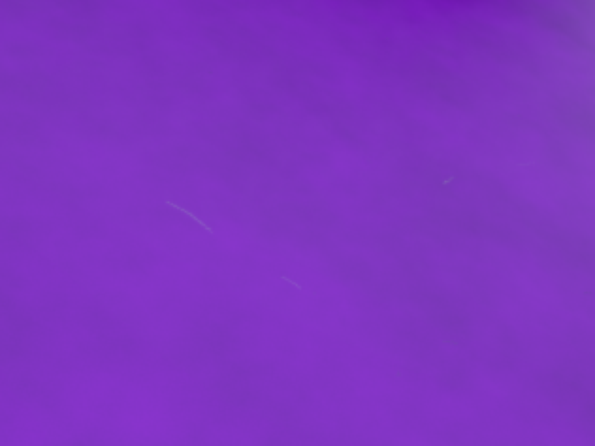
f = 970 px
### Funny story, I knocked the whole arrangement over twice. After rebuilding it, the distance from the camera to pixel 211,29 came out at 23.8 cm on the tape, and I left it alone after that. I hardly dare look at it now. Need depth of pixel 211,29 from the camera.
23.8 cm

